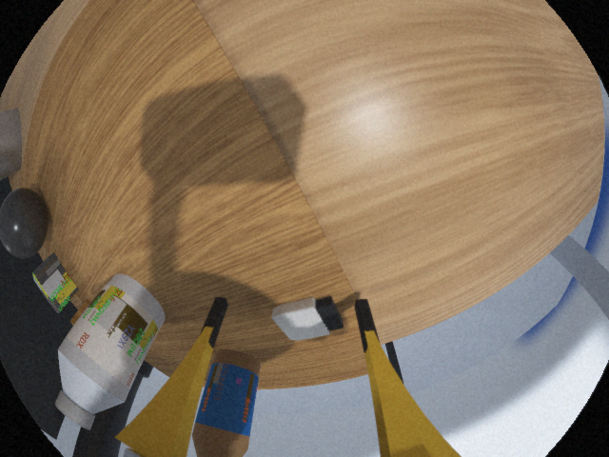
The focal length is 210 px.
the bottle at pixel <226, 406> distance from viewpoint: 10.9 cm
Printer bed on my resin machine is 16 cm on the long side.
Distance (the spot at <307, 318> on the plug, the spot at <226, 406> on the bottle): 10.3 cm
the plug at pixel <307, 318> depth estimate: 11.3 cm
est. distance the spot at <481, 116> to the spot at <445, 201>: 5 cm
